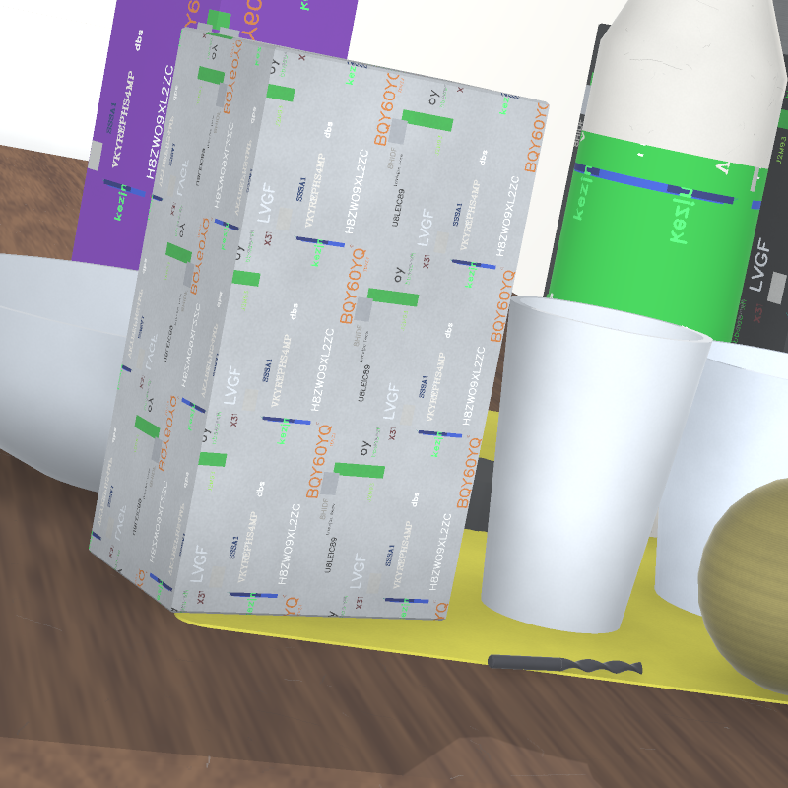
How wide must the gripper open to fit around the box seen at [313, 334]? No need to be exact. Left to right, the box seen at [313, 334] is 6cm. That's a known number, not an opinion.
6cm

